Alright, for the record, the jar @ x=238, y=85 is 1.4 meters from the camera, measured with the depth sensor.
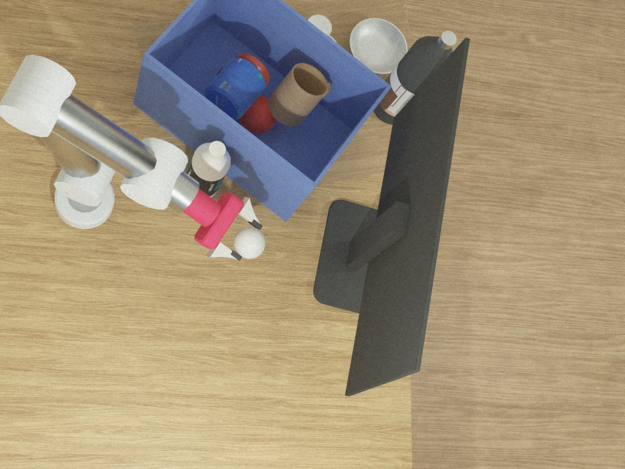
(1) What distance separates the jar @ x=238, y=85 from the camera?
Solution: 1.4 meters.
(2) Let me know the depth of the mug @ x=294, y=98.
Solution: 1.42 meters.
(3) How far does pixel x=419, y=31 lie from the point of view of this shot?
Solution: 2.29 meters.
